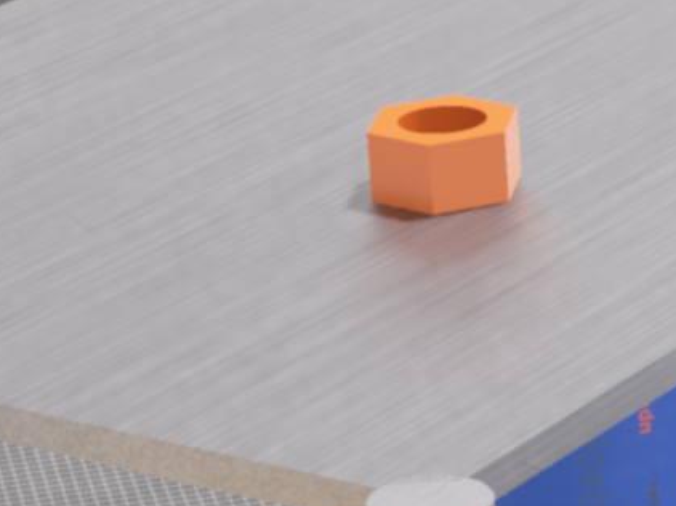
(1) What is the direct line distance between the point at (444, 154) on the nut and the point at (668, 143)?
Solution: 55 millimetres
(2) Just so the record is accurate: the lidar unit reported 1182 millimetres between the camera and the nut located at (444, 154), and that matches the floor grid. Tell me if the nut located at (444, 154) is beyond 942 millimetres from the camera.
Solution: yep
